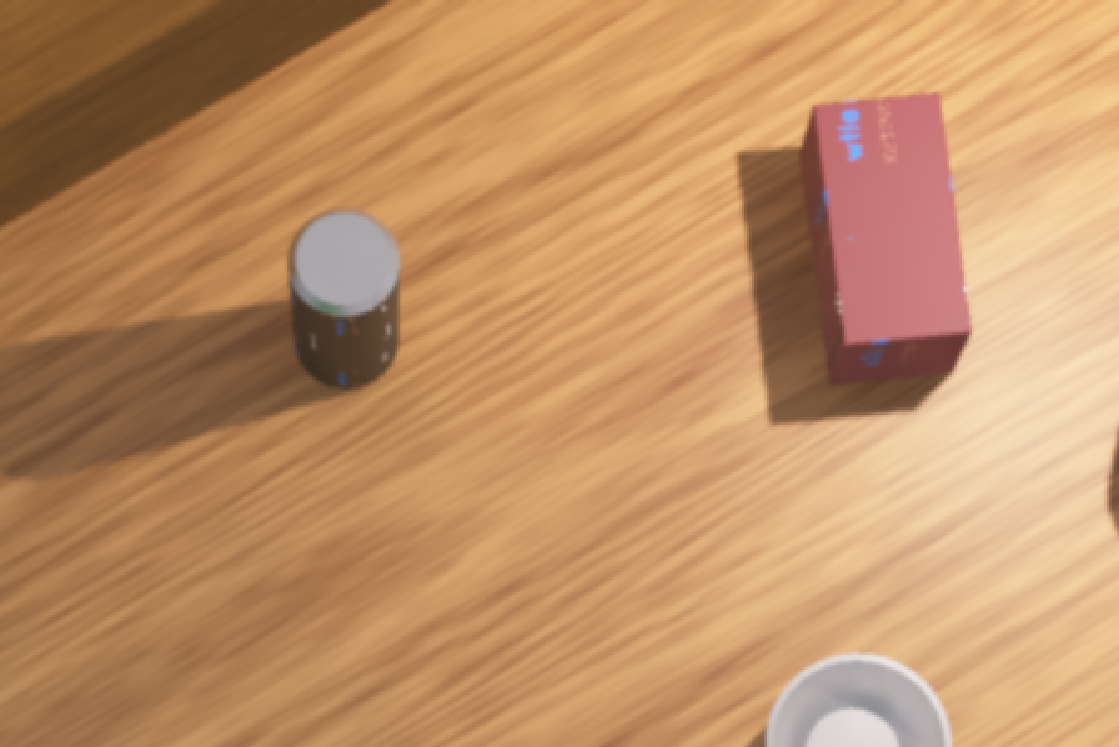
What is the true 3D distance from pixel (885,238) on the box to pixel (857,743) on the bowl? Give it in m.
0.25 meters
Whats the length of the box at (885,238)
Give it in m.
0.14 meters
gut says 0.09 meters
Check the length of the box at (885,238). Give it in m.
0.14 meters
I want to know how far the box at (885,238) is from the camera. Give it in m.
2 meters
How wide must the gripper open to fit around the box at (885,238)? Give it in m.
0.07 meters
